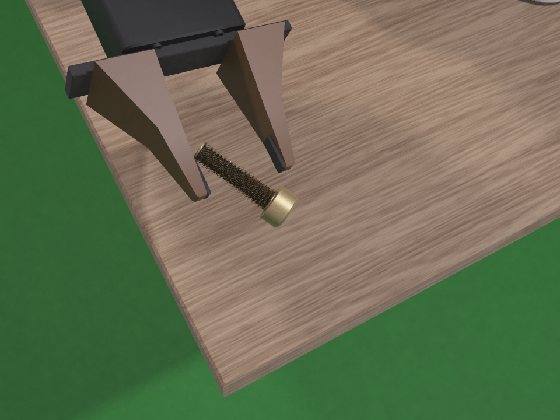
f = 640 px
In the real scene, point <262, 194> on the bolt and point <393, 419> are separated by 39.2 in, point to point.
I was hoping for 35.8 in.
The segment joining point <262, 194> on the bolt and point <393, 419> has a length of 39.2 in.
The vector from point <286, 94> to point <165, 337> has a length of 33.3 in.
